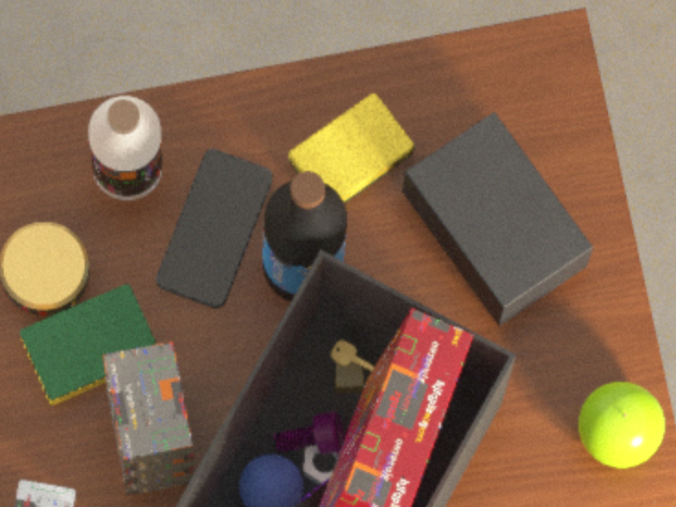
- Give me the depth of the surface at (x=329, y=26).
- 5.45 meters
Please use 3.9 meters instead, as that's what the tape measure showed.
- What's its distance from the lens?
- 3.9 meters
